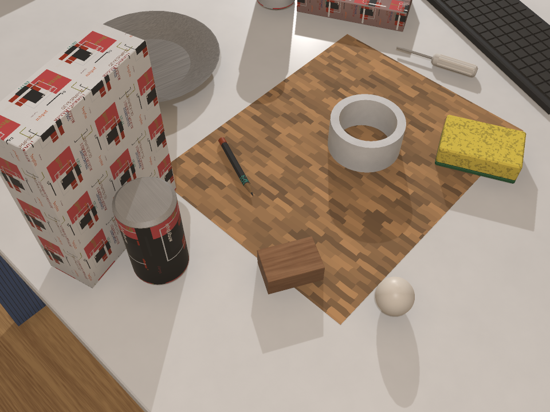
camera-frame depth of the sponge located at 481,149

about 77.4 cm

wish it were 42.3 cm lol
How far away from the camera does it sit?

about 77.4 cm

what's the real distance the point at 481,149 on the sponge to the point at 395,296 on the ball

about 25.9 cm

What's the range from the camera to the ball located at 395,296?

about 63.7 cm

